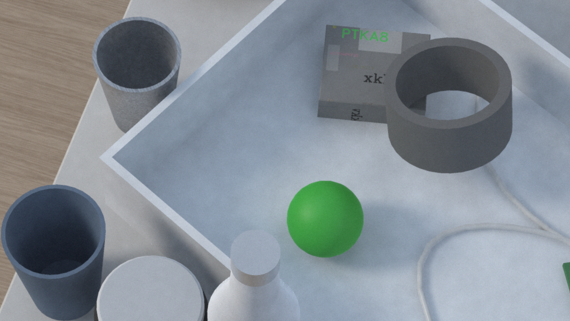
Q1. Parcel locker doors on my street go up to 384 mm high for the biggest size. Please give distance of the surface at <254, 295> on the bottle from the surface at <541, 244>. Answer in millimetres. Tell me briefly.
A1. My estimate is 322 mm.

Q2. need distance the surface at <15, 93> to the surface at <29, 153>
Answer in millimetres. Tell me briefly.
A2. The distance is about 87 mm.

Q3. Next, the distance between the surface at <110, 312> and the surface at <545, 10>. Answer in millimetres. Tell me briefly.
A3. Around 472 mm, point to point.

